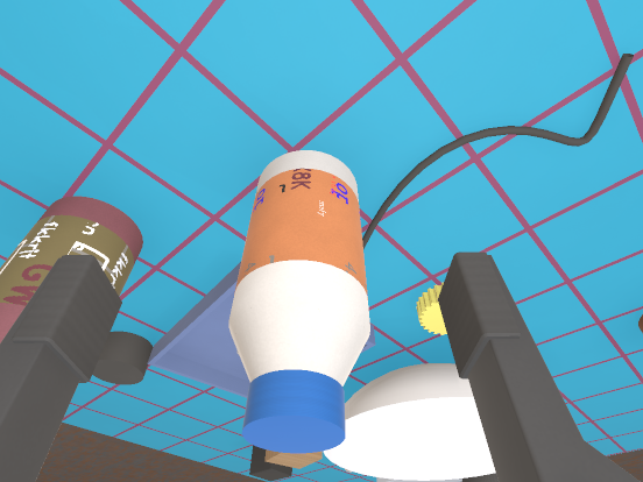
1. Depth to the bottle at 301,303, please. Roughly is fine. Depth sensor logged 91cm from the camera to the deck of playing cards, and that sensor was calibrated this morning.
12cm
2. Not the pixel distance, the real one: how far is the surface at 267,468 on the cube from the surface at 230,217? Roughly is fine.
32cm
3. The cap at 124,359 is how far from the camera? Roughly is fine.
27cm
